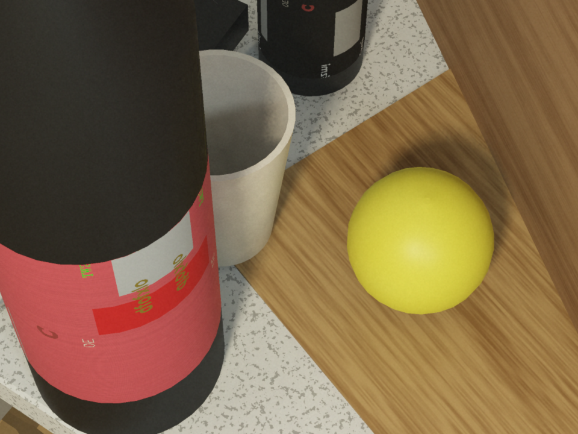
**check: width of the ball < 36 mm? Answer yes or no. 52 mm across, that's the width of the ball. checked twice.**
No

